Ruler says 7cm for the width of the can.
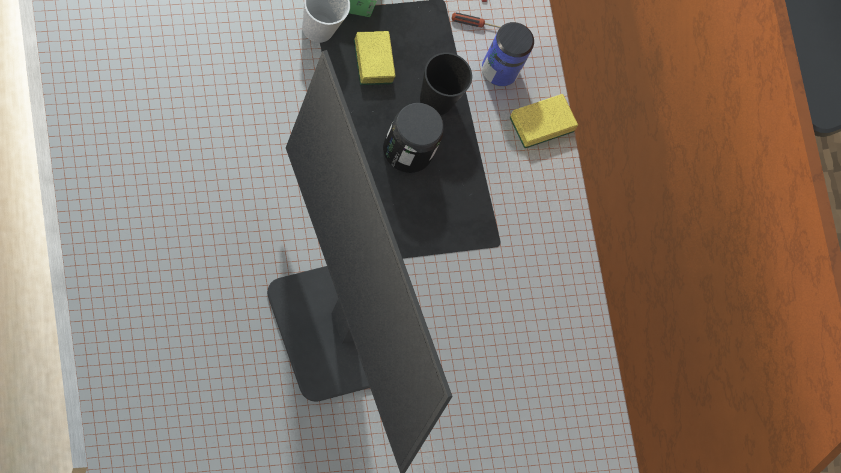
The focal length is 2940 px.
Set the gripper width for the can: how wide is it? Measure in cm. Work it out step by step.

Real span ~ 7.0 cm (as stated)
So the width is 7.0 cm.
